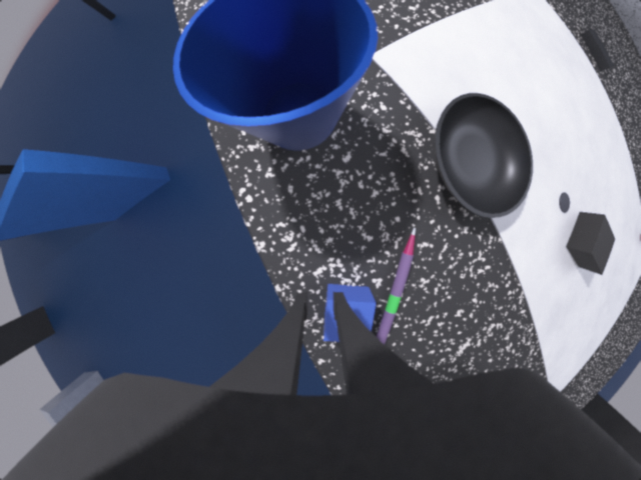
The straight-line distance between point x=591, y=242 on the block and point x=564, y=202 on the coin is 5 centimetres.
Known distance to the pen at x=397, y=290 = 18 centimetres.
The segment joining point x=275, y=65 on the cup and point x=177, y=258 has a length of 126 centimetres.
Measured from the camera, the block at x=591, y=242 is 14 centimetres away.
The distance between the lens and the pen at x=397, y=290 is 18 centimetres.
